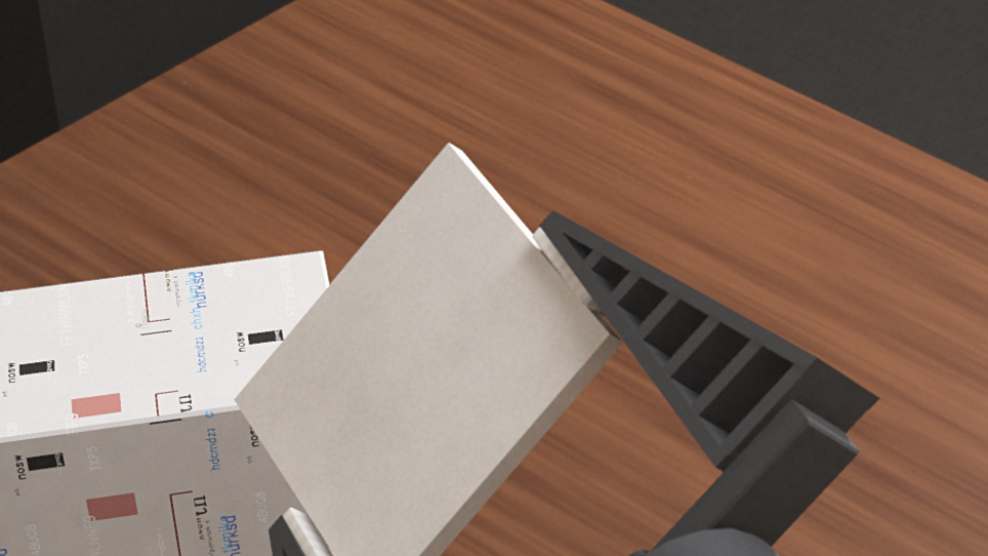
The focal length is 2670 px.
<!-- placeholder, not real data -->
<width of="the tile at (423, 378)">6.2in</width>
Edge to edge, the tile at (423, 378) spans 2.5in.
